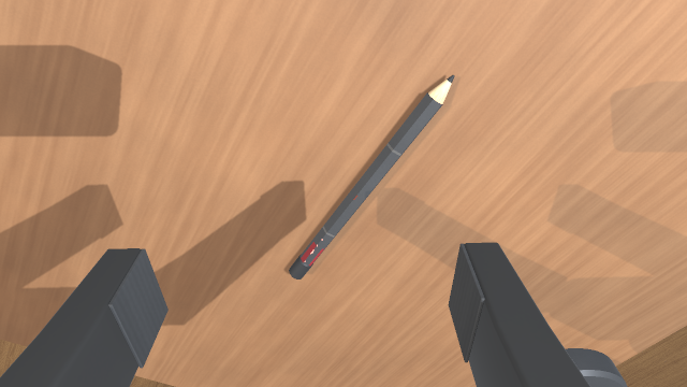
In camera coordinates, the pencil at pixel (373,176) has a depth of 0.194 m.
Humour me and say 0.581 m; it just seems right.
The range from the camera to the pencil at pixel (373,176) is 0.194 m.
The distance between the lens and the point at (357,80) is 0.175 m.
